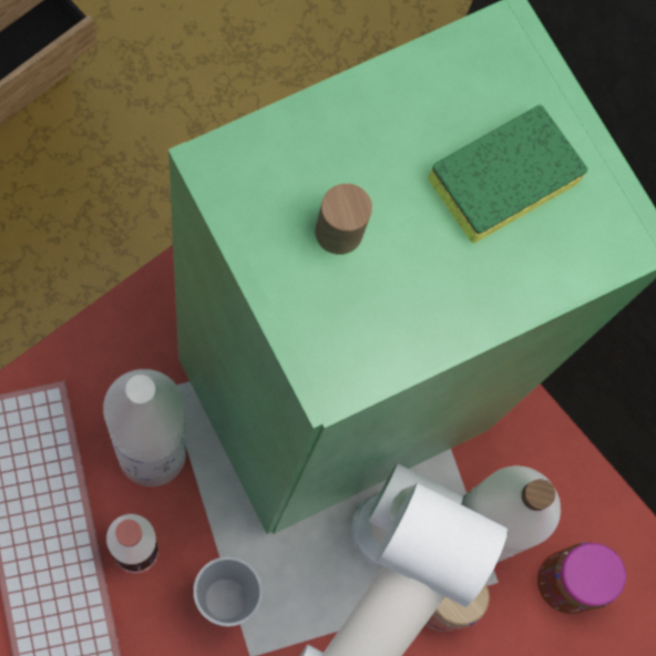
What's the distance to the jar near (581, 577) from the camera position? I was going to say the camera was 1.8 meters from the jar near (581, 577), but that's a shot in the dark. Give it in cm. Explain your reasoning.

Physical span ≈ 10.5 cm
Endpoints: (538, 588), (624, 567)
Span in pixels = √((624 - 538)² + (588 - 567)²) = 89 px
Focal length ≈ 1140 px
Depth = focal length · physical span / span in pixels = 1140 · 10.5 / 89 = 134.5 cm
